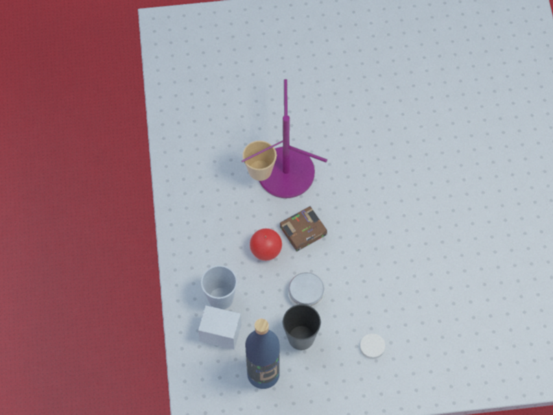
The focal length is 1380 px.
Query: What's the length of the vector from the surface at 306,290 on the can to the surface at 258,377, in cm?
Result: 26 centimeters.
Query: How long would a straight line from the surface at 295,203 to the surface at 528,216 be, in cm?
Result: 57 centimeters.
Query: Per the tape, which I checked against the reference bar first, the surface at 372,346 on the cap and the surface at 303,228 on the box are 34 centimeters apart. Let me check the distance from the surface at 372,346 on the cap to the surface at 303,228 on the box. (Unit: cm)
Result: 34 centimeters.
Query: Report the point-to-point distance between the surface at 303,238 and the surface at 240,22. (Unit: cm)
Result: 67 centimeters.
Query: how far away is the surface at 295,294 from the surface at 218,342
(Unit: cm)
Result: 21 centimeters.
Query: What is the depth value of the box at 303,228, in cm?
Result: 336 centimeters.
